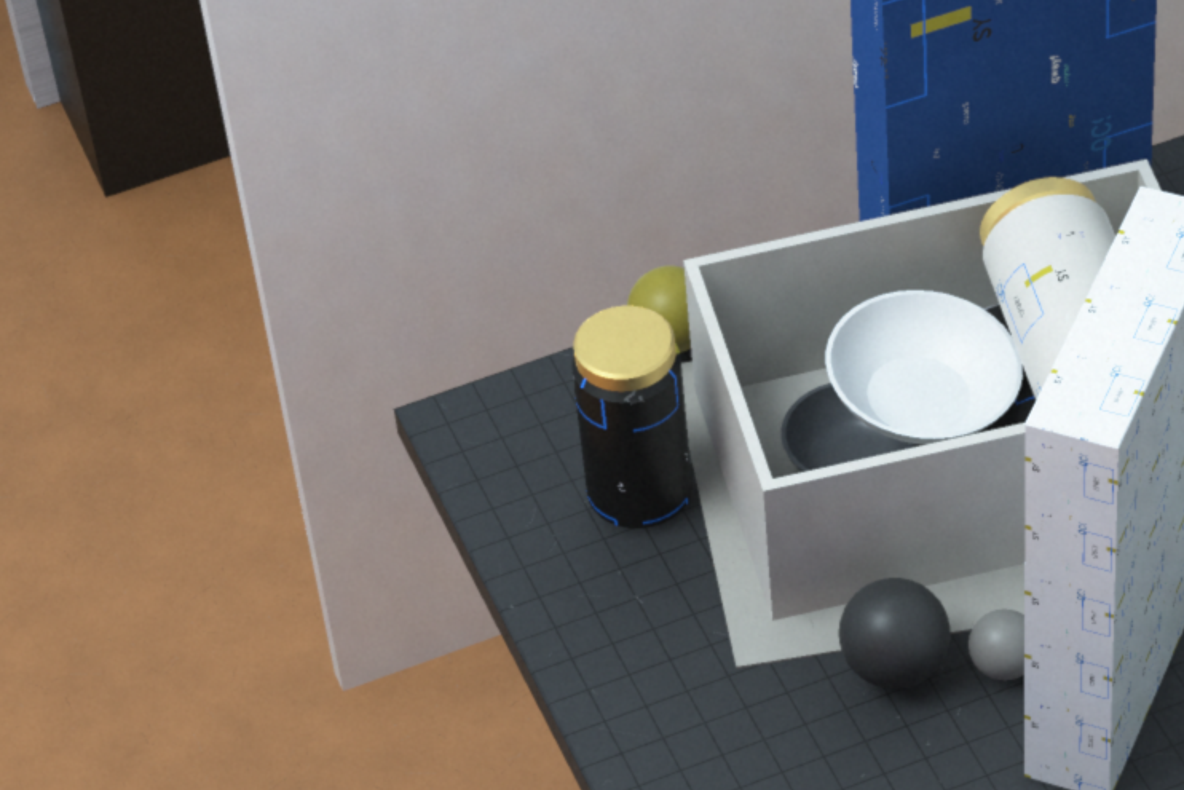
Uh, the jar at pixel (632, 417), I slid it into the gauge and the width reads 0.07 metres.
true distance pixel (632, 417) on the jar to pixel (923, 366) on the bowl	0.21 metres
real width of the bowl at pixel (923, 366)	0.13 metres
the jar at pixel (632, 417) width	0.07 metres
